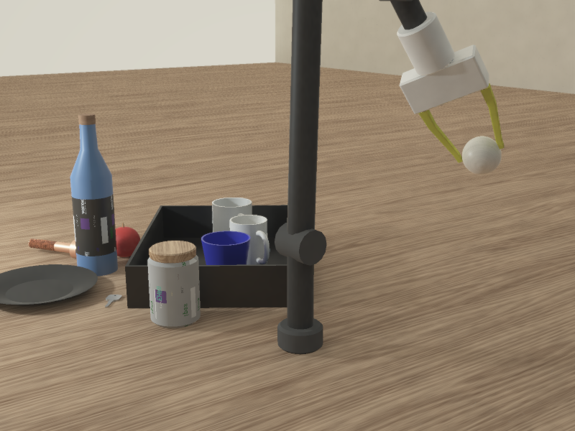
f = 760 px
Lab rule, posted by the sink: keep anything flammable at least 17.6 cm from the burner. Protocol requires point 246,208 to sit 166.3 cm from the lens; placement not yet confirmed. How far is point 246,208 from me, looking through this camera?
154.8 cm
